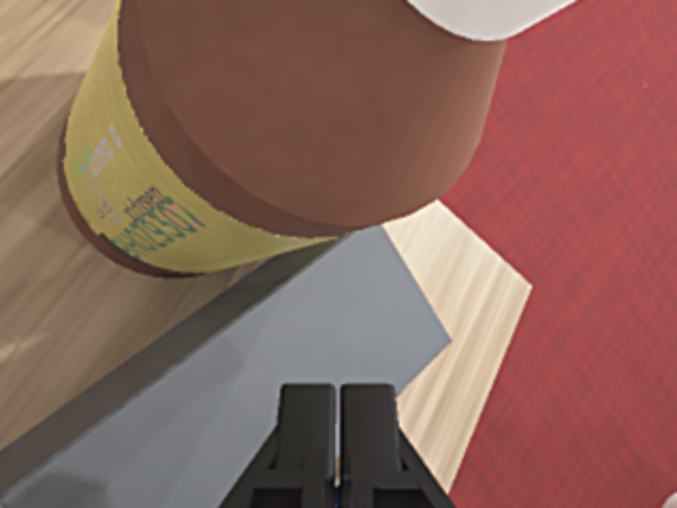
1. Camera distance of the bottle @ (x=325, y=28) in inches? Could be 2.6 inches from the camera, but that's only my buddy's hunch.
3
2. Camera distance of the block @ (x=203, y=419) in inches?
5.4
